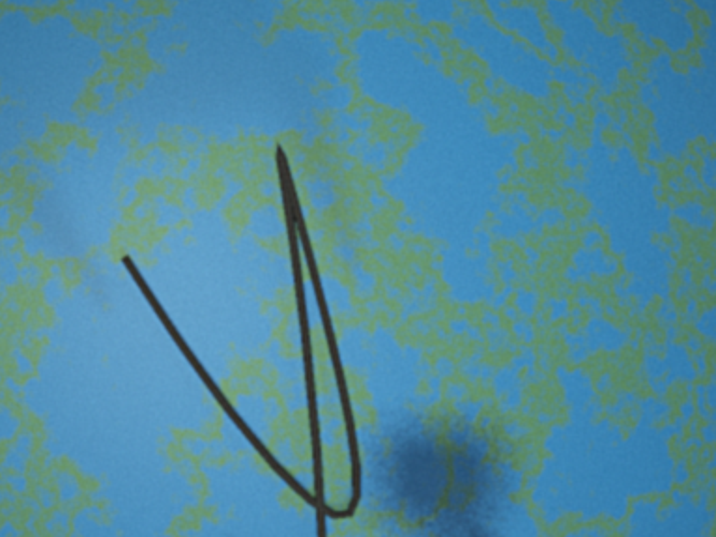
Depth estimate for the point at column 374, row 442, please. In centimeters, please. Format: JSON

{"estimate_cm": 21.7}

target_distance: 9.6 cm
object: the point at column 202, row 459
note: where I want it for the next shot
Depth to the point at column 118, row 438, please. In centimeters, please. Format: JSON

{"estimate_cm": 20.2}

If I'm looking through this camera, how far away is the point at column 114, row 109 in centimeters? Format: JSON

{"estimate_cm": 22.3}

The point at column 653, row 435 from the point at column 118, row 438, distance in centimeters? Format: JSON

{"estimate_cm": 22.6}

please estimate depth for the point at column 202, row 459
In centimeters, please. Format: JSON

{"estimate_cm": 20.6}

